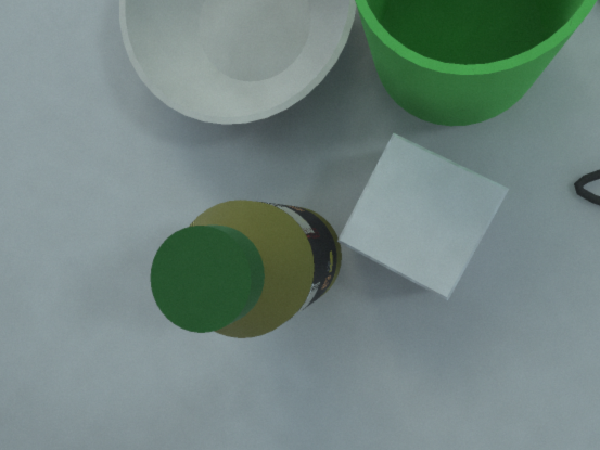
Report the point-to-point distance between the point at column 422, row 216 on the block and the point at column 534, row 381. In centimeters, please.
9.6 cm
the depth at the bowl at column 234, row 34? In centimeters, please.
26.4 cm
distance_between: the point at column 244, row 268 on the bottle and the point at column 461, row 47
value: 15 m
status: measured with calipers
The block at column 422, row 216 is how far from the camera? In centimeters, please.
20.8 cm
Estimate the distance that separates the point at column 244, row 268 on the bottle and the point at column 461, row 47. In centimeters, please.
Roughly 15.4 cm. The 15 m figure must have the wrong number or unit.
